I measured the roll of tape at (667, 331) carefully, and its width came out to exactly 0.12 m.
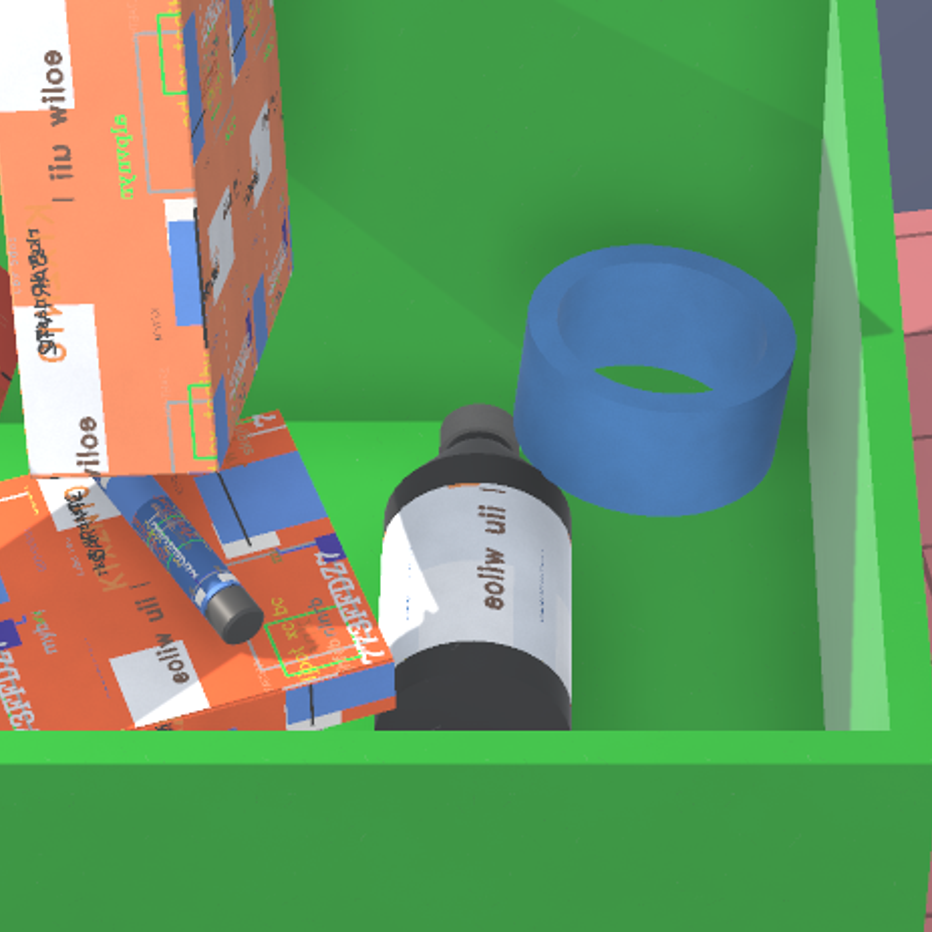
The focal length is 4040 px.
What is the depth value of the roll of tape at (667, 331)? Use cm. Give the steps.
Actual size = 12.0 cm (as stated)
Edge pixels: (522, 362), (783, 399)
Size in the image = √((783 - 522)² + (399 - 362)²) = 264 px
Depth = focal length × actual size / size in the image = 4040 × 12.0 / 264 = 183.6 cm
